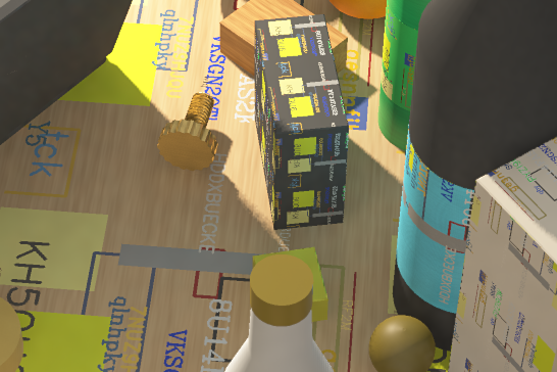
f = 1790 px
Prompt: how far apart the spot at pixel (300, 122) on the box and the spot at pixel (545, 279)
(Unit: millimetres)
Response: Measured in 3D, the distance from the spot at pixel (300, 122) on the box to the spot at pixel (545, 279) is 228 mm.

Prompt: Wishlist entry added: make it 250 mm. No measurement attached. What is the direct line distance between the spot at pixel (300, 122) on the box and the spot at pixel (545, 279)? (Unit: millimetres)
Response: Between the spot at pixel (300, 122) on the box and the spot at pixel (545, 279), the distance is 228 mm.

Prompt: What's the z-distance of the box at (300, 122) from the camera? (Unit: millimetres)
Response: The box at (300, 122) is at a depth of 1086 mm.

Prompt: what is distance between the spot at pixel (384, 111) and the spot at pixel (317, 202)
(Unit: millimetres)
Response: The Euclidean distance from the spot at pixel (384, 111) to the spot at pixel (317, 202) measures 92 mm.

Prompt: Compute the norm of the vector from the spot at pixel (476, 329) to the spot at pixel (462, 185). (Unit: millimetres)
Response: Taking depth into account, the spot at pixel (476, 329) and the spot at pixel (462, 185) are 88 mm apart.

